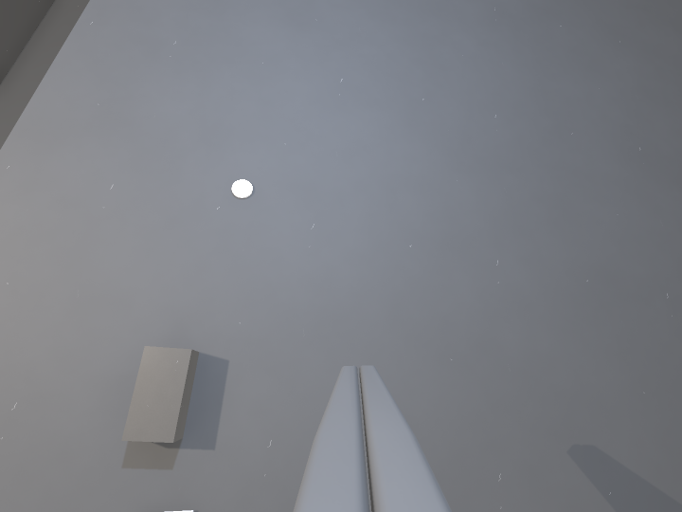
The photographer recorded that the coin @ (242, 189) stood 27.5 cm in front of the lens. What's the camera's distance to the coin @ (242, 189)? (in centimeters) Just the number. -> 27.5
